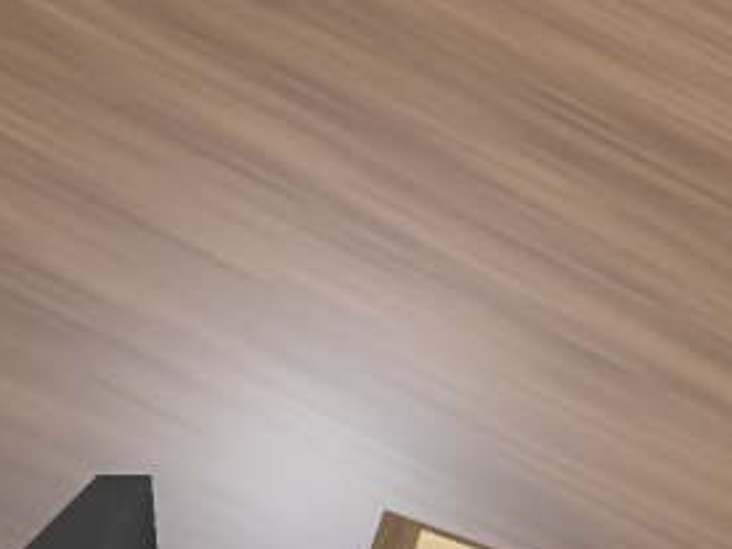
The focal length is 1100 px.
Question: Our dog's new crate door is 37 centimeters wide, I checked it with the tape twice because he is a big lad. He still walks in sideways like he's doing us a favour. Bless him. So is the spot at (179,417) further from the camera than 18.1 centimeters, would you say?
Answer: no

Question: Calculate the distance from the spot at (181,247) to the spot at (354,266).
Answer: 2 centimeters

